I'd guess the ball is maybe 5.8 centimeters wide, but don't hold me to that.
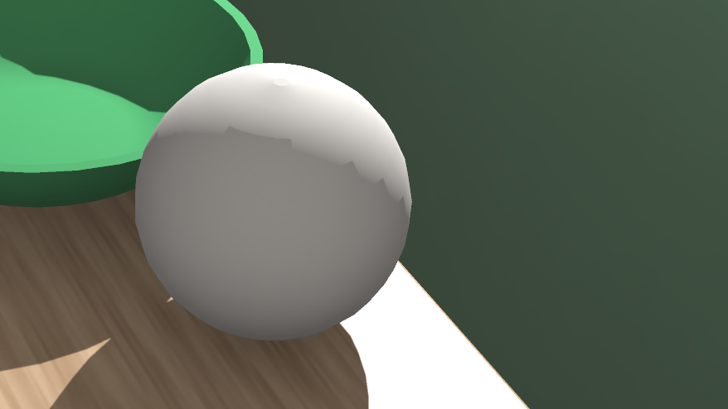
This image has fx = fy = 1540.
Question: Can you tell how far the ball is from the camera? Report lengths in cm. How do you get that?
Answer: Real span ~ 5.5 cm
Endpoints: (142, 245), (404, 158)
Apparent span = sqrt((404 - 142)**2 + (245 - 158)**2) = 276 px
Depth = focal length * real span / apparent span = 1540 * 5.5 / 276 = 30.7 cm
